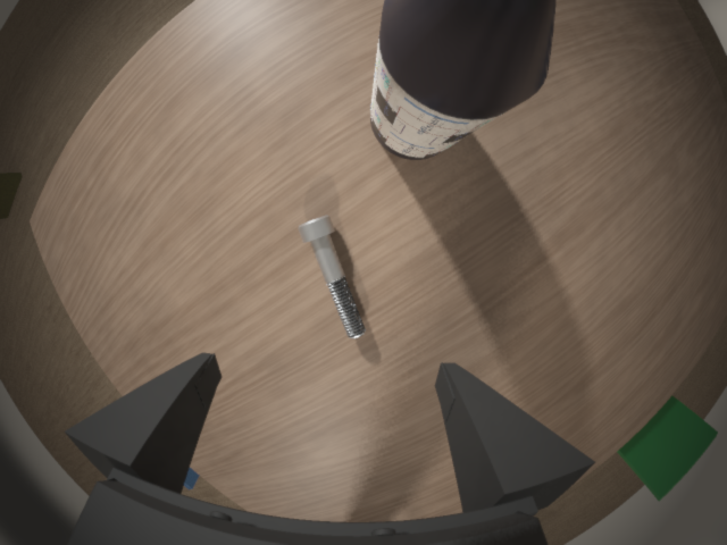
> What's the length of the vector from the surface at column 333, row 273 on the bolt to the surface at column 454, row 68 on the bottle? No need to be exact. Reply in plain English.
A straight line from the surface at column 333, row 273 on the bolt to the surface at column 454, row 68 on the bottle would be 16cm long.
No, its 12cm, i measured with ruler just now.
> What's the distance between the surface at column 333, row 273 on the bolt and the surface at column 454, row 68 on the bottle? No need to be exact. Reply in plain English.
The 3D distance between the surface at column 333, row 273 on the bolt and the surface at column 454, row 68 on the bottle comes to 12cm.
